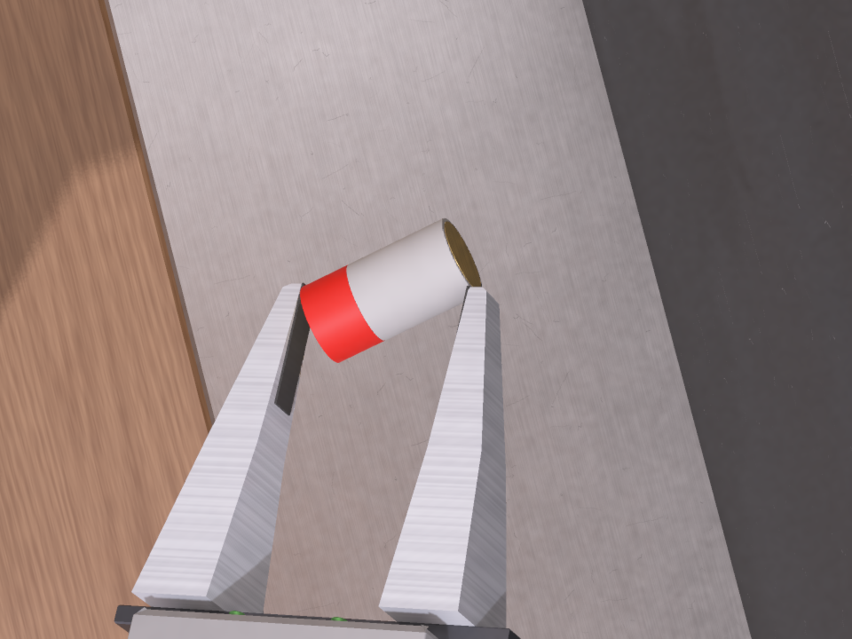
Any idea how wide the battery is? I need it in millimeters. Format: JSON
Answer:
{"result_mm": 25}
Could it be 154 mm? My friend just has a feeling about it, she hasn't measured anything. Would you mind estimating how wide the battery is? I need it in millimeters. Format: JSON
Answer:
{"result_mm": 25}
